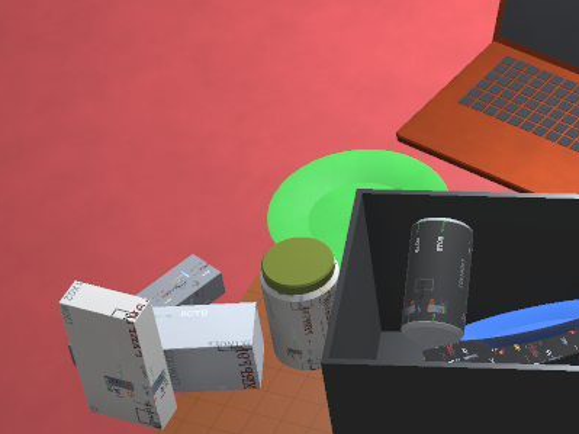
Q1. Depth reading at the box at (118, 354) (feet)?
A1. 7.5

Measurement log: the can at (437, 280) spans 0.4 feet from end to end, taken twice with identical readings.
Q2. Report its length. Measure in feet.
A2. 0.4

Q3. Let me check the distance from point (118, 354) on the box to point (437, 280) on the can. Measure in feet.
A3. 1.1

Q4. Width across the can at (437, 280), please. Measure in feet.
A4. 0.2

